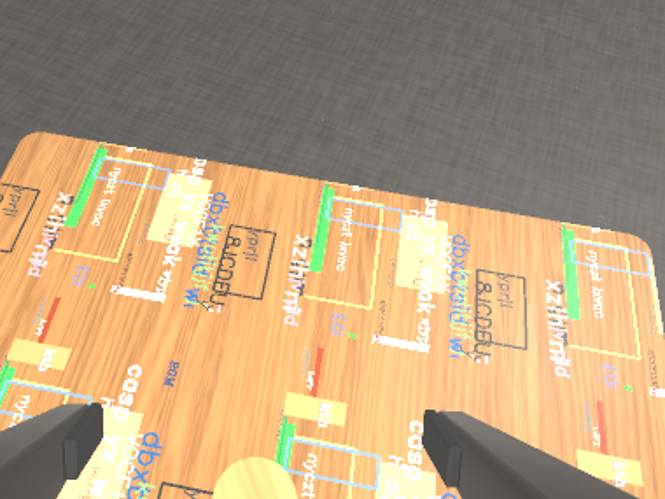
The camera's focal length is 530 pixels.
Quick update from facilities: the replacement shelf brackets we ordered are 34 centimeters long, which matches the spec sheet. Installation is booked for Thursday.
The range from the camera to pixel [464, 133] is 39.4 centimeters.
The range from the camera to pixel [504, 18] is 46.2 centimeters.
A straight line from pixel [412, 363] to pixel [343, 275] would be 6.5 centimeters long.
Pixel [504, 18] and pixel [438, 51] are 7.3 centimeters apart.
